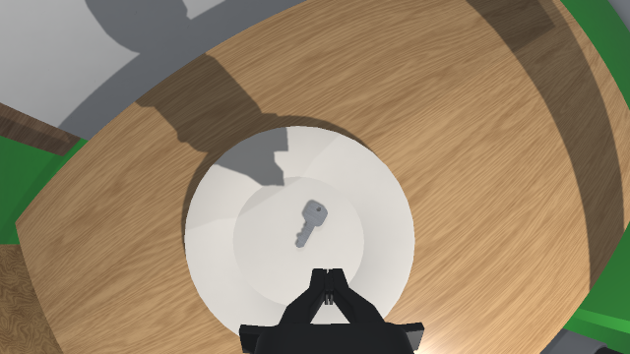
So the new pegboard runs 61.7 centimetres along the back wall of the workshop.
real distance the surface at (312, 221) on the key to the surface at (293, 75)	15.2 centimetres
